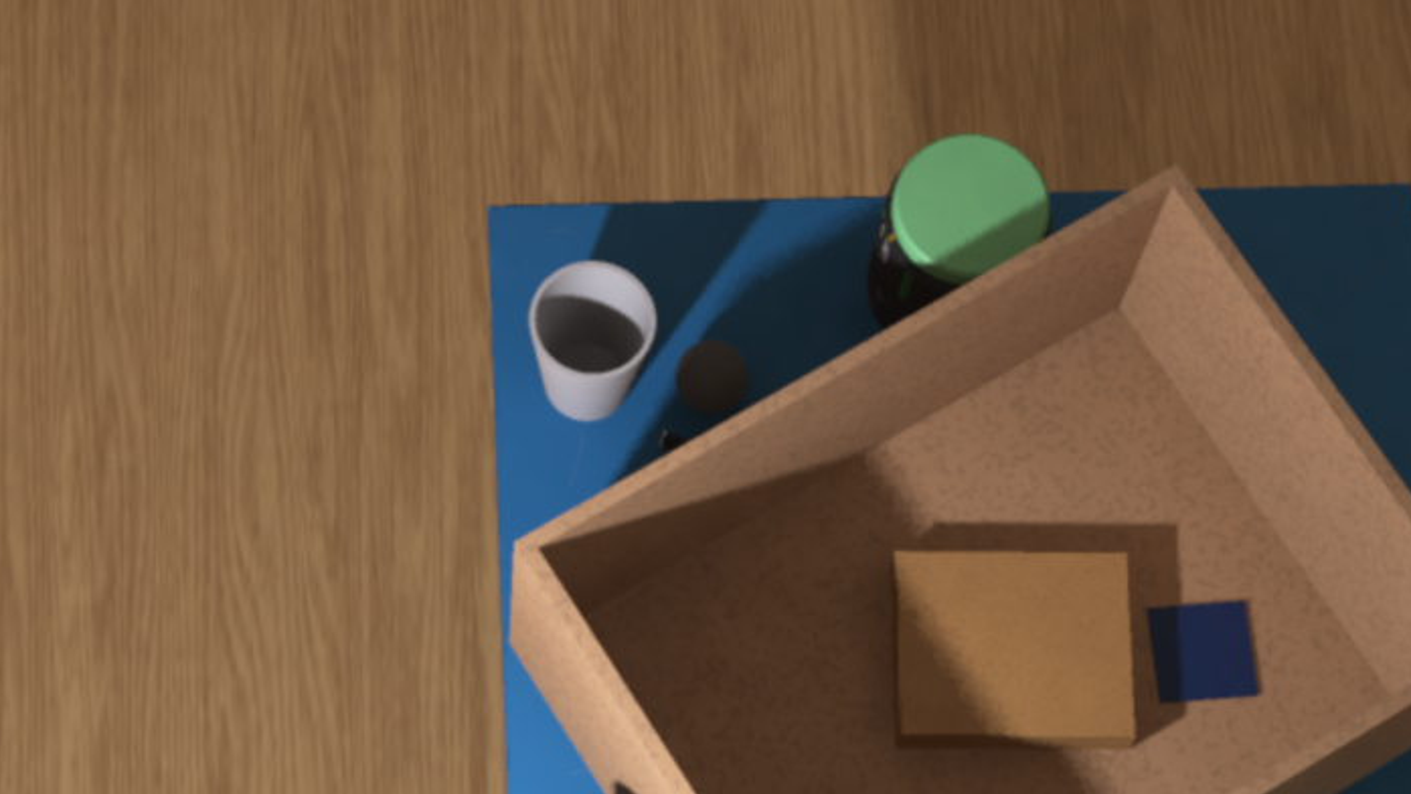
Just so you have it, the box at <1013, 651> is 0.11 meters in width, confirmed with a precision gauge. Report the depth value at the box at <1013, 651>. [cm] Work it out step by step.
Actual size ≈ 11.0 cm (as stated)
Edge pixels: (893, 650), (1130, 650)
Size in the image = 1130 − 893 = 237 px
Focal length ≈ 3920 px
Depth = focal length × actual size / size in the image = 3920 × 11.0 / 237 = 181.9 cm
